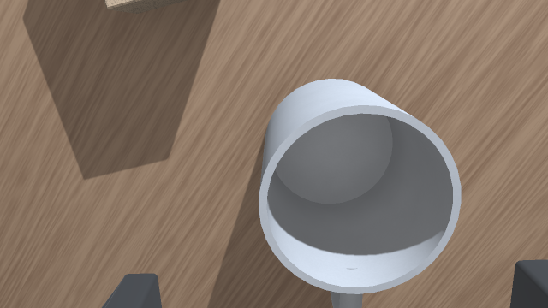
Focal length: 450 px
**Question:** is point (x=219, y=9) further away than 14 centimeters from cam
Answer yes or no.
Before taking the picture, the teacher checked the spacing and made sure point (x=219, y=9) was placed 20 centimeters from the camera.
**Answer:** yes

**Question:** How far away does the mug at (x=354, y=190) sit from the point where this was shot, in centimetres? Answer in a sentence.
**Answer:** The mug at (x=354, y=190) sits 22 centimeters from the camera.

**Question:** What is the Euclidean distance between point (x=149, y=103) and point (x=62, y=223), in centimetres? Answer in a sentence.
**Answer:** Measured in 3D, the distance from point (x=149, y=103) to point (x=62, y=223) is 8 centimeters.

